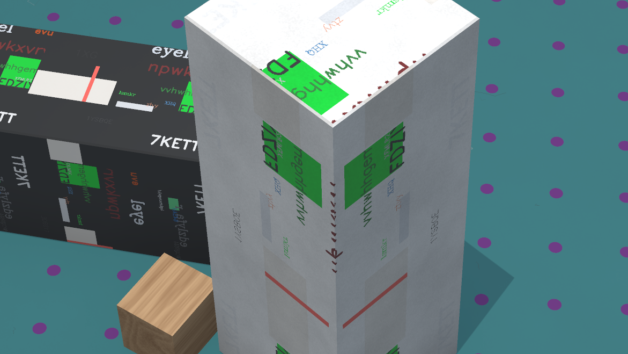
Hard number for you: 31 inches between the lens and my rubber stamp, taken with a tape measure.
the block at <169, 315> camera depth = 30.3 inches
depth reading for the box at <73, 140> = 30.6 inches
